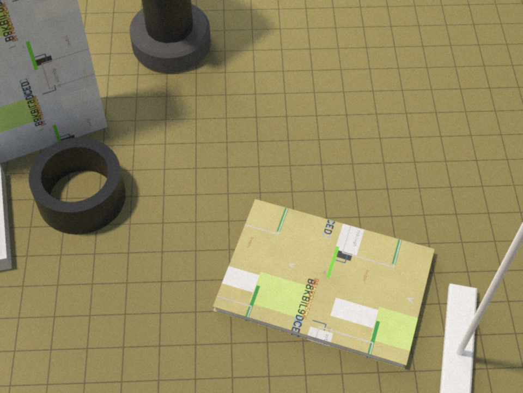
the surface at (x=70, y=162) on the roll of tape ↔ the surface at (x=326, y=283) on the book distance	33.6 centimetres
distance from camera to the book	91.5 centimetres
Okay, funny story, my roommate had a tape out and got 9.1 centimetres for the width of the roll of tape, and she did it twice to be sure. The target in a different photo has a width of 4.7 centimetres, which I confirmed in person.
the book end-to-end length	19.4 centimetres
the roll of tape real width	9.1 centimetres
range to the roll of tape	90.2 centimetres
